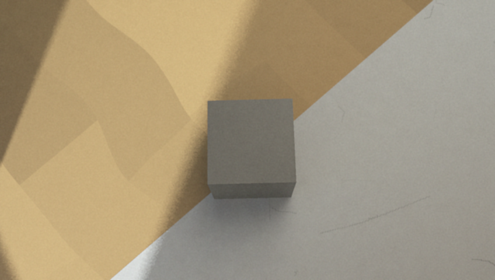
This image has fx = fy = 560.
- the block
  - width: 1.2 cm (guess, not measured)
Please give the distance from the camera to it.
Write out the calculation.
Real size ≈ 4.0 cm
Edges: (207, 149), (294, 147)
Size in pixels = sqrt((294 - 207)^2 + (149 - 147)^2) = 87 px
Depth = focal length * real size / size in pixels = 560 * 4.0 / 87 = 25.7 cm
